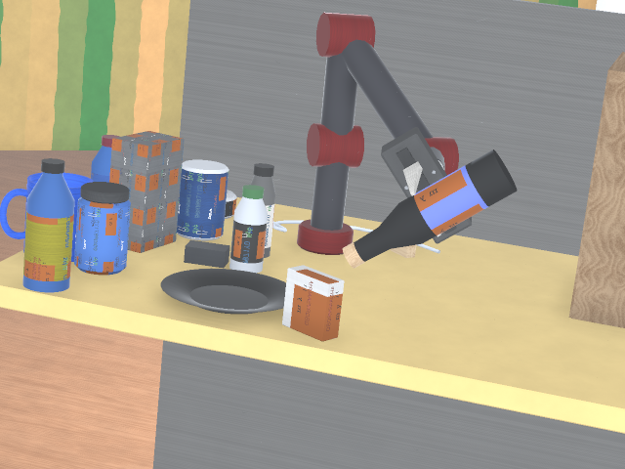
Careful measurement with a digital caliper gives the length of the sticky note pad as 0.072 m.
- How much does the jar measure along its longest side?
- 0.13 m
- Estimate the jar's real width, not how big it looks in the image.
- 0.07 m
